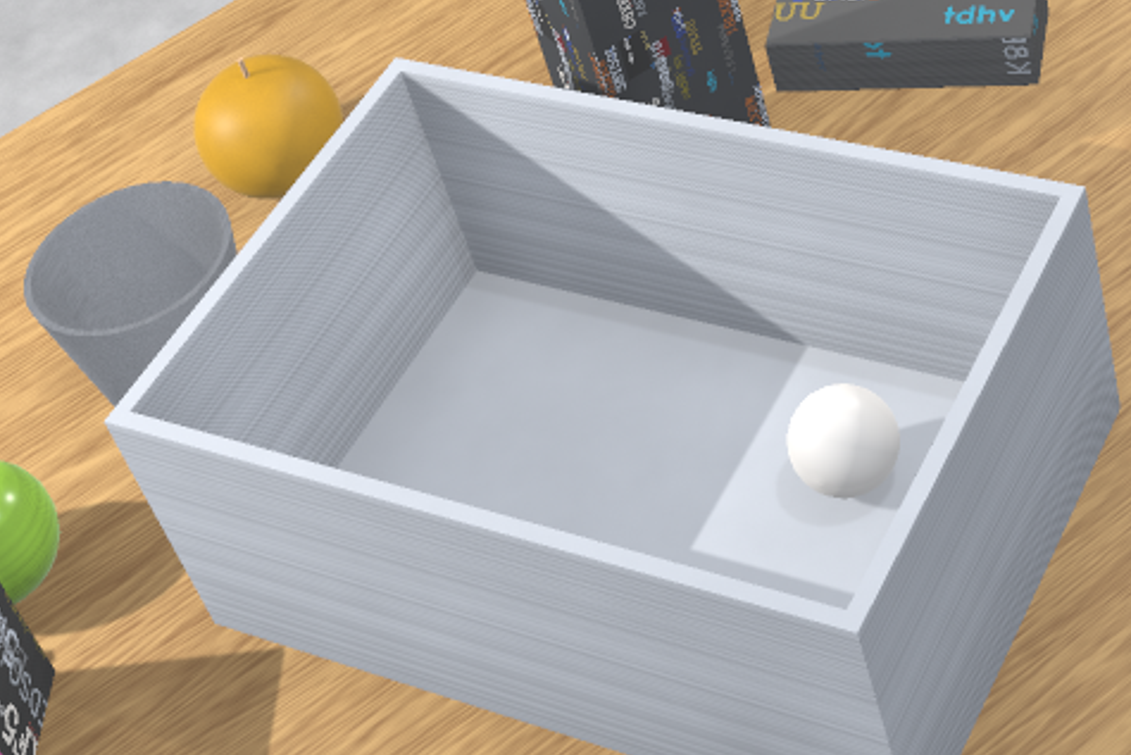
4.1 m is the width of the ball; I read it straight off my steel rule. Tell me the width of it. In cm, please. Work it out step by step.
4.1 m can't be right, so I'll go by the picture.
Depth: about 94.9 cm
Edge pixels: (789, 440), (898, 440)
Size in the image = 898 - 789 = 109 px
Focal length: about 2540 px
True size = depth * size in the image / focal length = 94.9 * 109 / 2540 = 4.1 cm
